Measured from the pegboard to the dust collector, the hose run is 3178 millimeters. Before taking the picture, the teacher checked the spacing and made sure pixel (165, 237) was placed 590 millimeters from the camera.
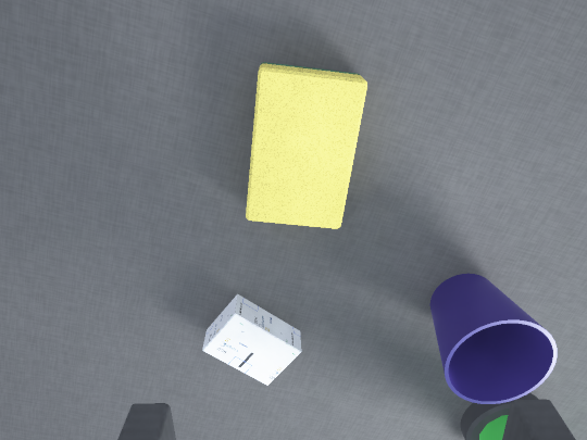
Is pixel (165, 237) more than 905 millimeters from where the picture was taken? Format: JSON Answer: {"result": false}
